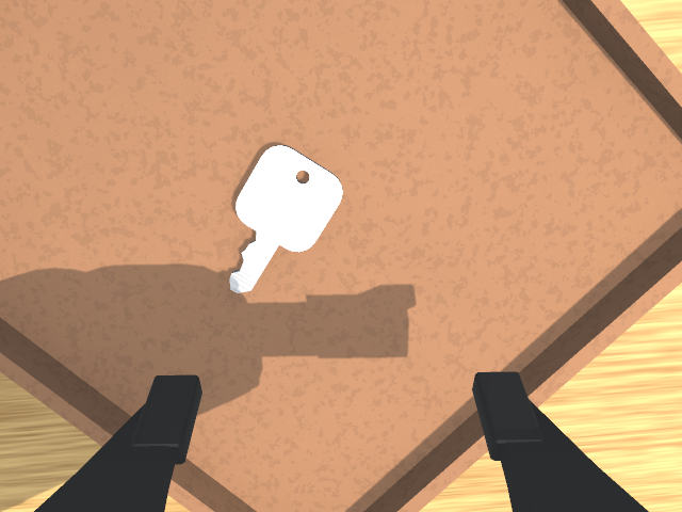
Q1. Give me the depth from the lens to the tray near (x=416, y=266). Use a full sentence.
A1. The distance between the lens and the tray near (x=416, y=266) is 6.8 inches.

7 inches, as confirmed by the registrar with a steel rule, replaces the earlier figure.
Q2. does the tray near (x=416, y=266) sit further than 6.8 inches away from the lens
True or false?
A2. True

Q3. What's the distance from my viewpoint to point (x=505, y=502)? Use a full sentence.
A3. The distance between the lens and point (x=505, y=502) is 8.1 inches.

